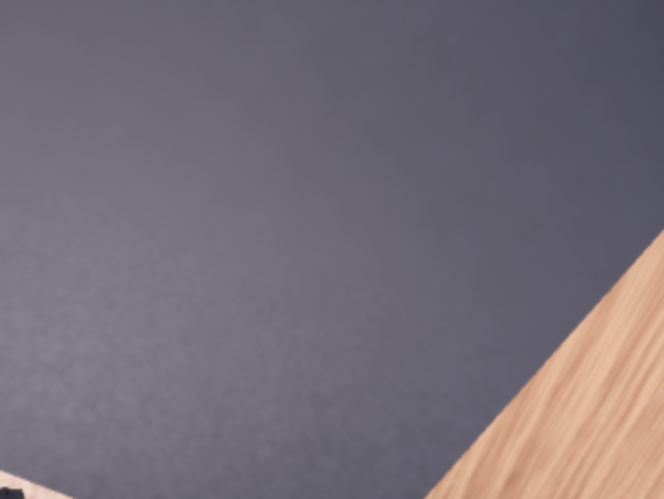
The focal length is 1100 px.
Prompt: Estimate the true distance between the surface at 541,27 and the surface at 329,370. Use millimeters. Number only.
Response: 120

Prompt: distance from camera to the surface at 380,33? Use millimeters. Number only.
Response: 266

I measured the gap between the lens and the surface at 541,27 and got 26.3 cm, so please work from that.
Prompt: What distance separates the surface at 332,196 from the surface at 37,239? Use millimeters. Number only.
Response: 81

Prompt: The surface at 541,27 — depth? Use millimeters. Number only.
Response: 263

